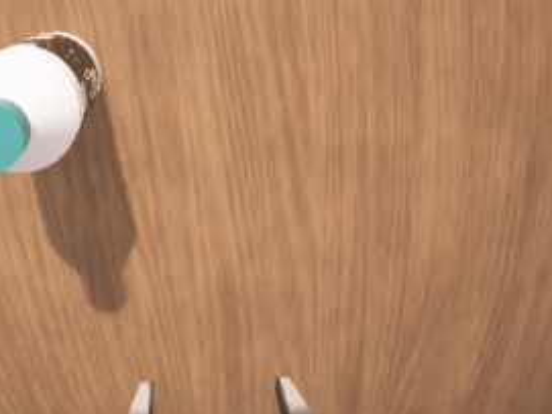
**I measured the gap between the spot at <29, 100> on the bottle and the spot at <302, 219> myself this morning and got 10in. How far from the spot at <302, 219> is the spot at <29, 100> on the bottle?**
10in

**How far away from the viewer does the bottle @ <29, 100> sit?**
8in

